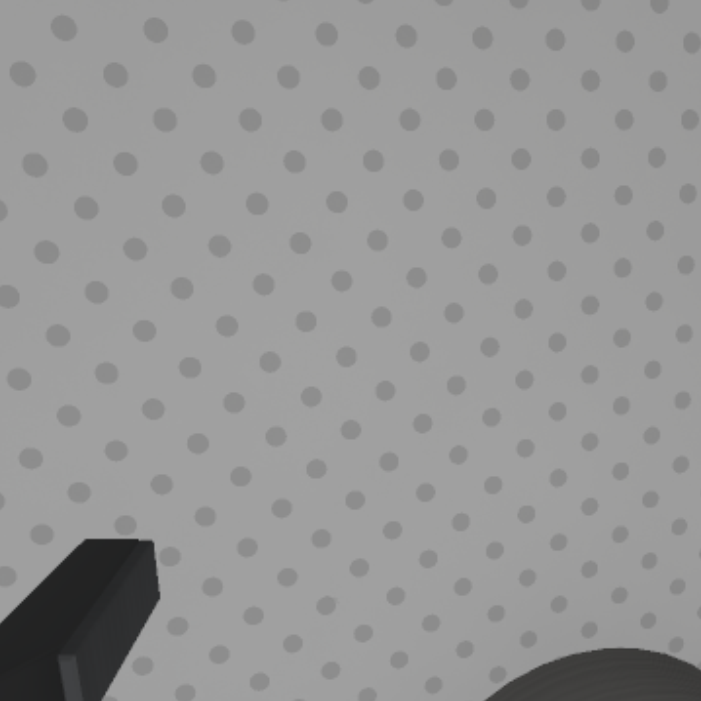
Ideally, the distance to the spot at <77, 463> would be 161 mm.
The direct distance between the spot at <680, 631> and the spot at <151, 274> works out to 155 mm.
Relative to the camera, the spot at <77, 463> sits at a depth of 145 mm.
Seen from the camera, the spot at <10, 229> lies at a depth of 139 mm.
